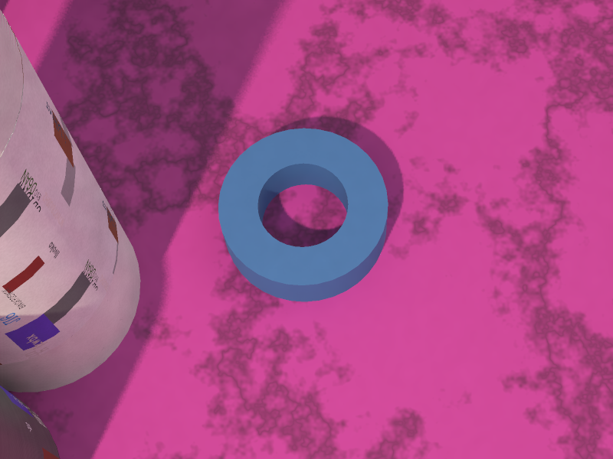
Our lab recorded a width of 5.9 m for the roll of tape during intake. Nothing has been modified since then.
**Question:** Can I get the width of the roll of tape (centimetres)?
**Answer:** It looks closer to 5.9 cm, so I'd double-check that 5.9 m.

